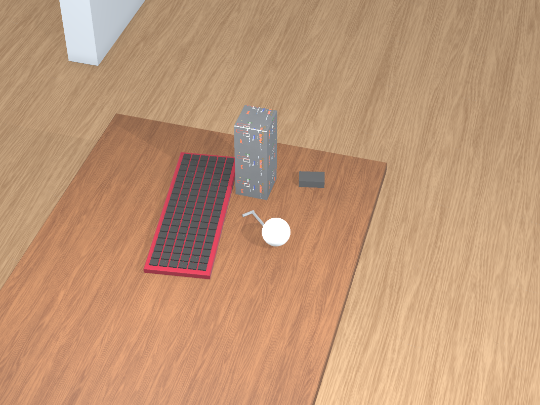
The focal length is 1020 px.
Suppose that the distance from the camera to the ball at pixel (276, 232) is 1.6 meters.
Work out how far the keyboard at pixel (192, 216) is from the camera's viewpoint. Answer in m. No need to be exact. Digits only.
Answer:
1.7
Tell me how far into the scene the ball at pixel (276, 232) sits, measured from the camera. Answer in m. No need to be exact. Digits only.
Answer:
1.6
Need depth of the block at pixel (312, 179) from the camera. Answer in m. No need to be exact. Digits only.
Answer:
1.7
